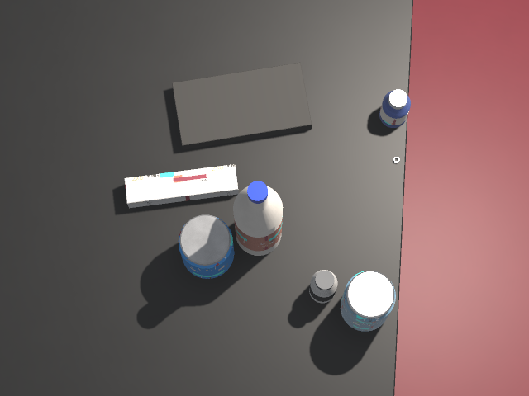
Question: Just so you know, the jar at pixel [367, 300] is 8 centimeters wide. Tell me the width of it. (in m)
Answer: Width-wise, the jar at pixel [367, 300] comes in at 0.08 m.

